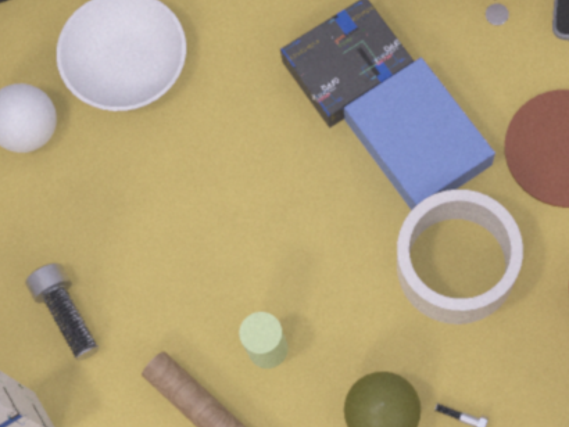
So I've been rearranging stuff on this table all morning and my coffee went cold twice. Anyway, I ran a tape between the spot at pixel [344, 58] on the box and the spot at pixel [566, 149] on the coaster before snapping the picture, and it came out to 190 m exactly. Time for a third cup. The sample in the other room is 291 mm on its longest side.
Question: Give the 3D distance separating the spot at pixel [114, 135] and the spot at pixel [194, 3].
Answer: It comes to 130 mm.

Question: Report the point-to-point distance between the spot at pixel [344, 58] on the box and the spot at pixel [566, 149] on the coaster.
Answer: Roughly 190 mm. The 190 m figure must have the wrong number or unit.

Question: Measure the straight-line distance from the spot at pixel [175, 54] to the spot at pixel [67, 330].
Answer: It's about 238 mm.

